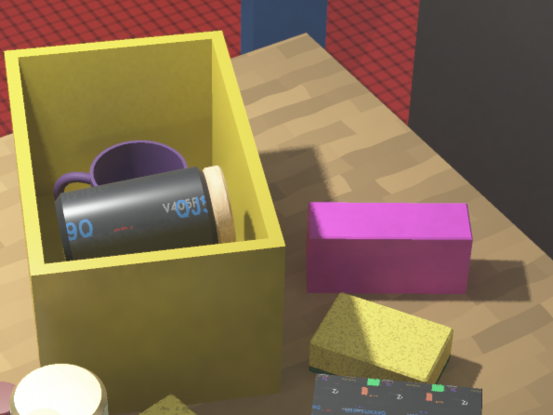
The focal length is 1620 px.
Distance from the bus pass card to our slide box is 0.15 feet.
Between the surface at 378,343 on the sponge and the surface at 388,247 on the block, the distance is 0.3 feet.
